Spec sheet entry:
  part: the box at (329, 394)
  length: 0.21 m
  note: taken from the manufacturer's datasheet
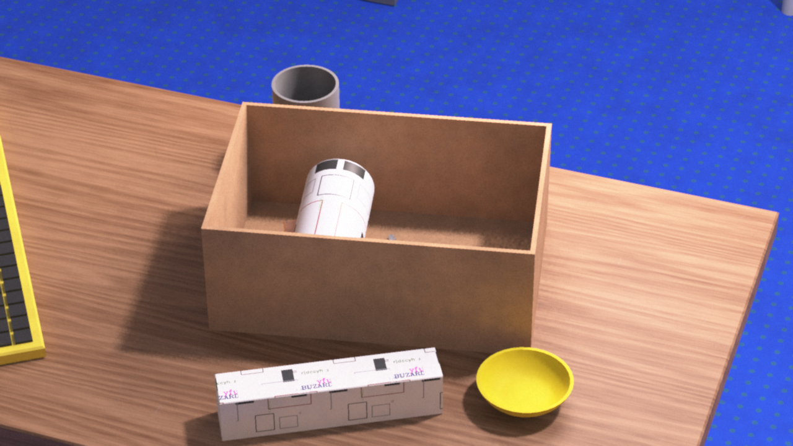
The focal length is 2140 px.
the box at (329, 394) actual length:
0.21 m
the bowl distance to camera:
2.05 m
